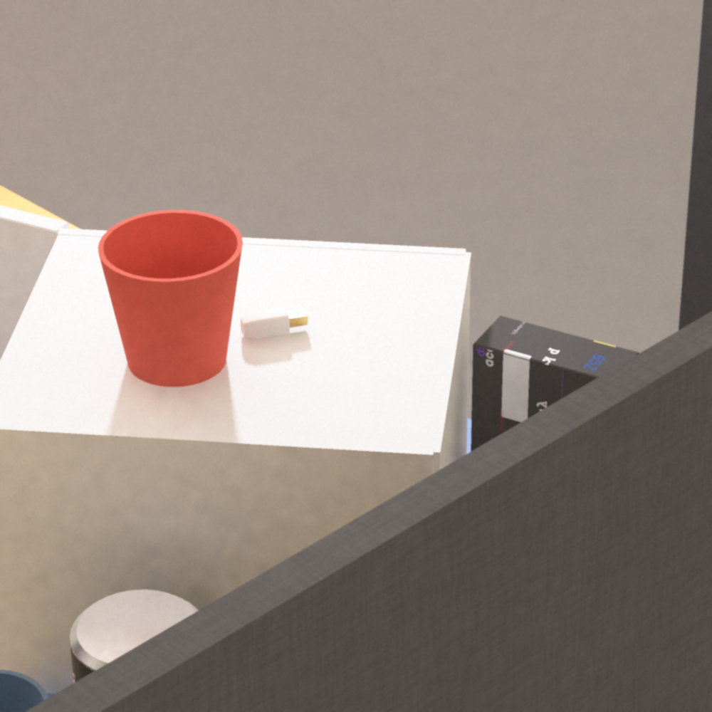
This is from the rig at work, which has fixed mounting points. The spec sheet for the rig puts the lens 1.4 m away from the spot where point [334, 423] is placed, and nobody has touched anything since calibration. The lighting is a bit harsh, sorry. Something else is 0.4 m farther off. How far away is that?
1.8 m
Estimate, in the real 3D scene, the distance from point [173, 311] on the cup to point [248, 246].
roughly 0.197 m
